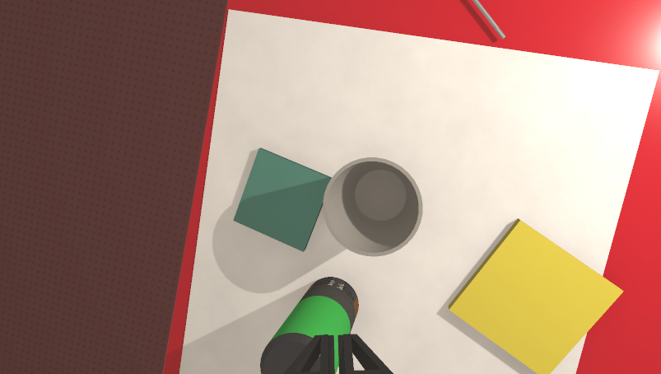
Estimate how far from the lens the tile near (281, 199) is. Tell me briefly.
The depth of the tile near (281, 199) is 42.2 centimeters.
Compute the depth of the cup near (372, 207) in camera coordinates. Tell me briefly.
The depth of the cup near (372, 207) is 40.9 centimeters.
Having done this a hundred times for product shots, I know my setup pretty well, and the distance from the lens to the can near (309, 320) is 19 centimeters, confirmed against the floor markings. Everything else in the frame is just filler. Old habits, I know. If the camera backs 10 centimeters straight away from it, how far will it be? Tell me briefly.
That comes to 29 centimeters.
